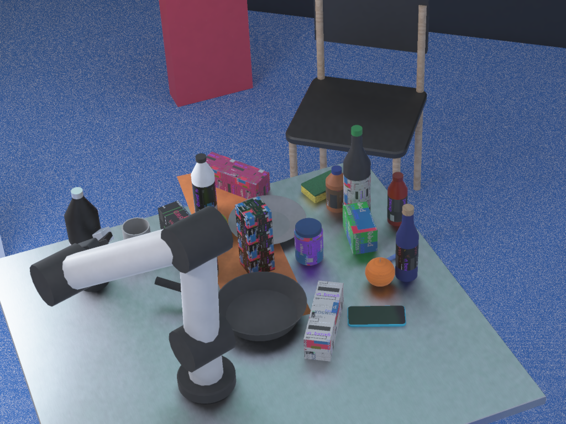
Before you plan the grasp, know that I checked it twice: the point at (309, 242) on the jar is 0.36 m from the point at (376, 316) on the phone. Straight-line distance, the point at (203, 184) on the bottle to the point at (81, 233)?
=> 0.54 m
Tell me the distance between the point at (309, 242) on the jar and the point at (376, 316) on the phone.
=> 0.36 m
